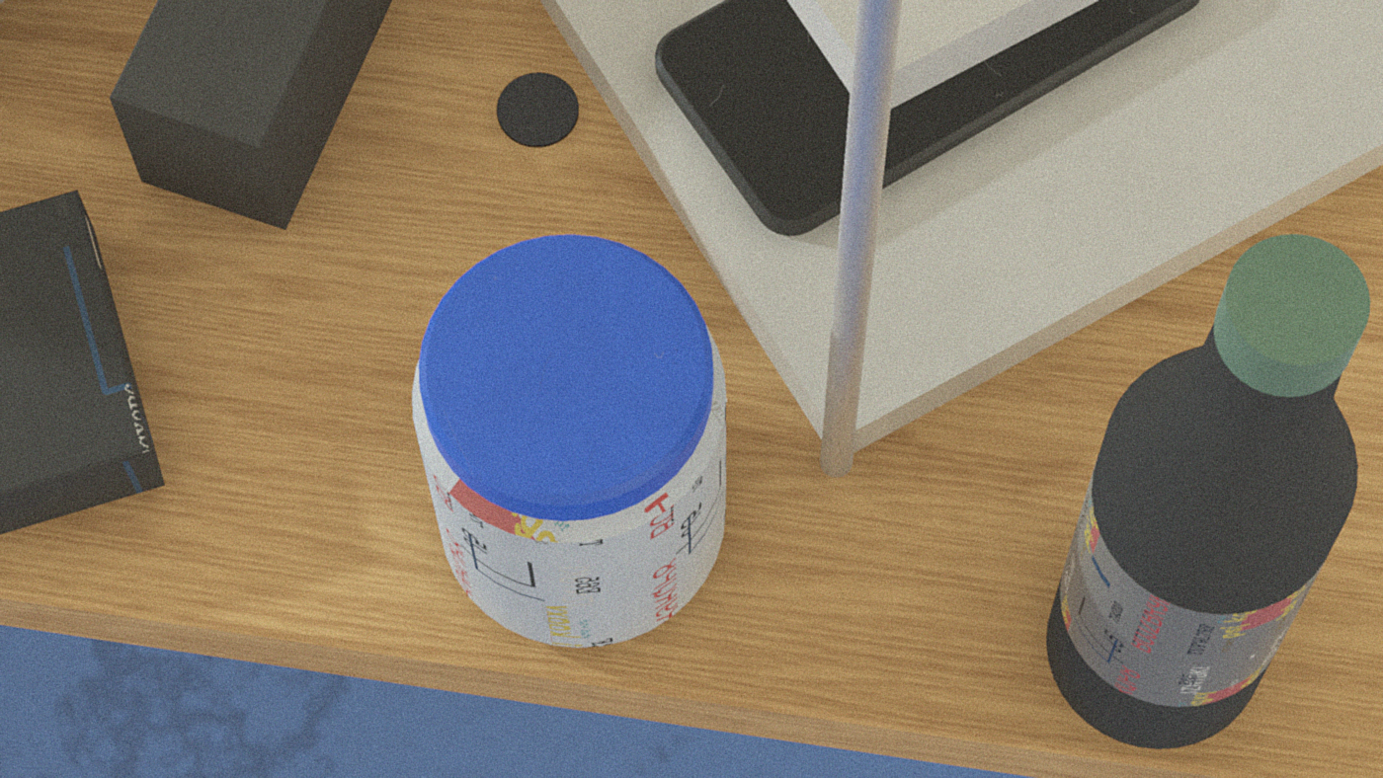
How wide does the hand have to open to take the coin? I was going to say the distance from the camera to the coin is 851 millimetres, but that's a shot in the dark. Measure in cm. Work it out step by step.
Depth ≈ 92.3 cm
Edges: (497, 110), (578, 110)
Apparent span = 578 - 497 = 81 px
Focal length ≈ 3110 px
Real span = depth × apparent span / focal length = 92.3 × 81 / 3110 = 2.4 cm
